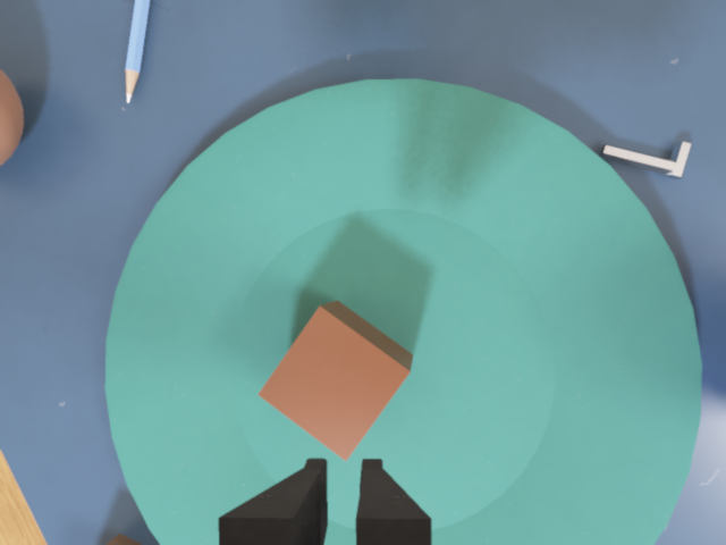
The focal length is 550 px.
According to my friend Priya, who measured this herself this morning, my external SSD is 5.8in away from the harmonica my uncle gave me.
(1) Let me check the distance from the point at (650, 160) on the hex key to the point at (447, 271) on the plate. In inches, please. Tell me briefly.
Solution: It comes to 3.9in.
